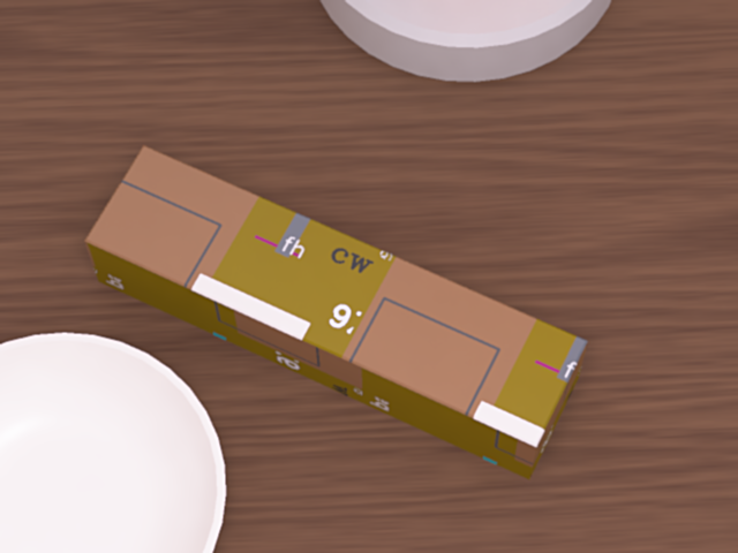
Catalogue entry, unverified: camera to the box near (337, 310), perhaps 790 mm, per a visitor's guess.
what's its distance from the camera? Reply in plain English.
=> It's about 704 mm away.
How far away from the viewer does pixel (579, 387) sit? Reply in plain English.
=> Roughly 732 mm from the viewpoint.
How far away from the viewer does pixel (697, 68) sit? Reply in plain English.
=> Roughly 793 mm from the viewpoint.
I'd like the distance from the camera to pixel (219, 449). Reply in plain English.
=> Around 693 mm.
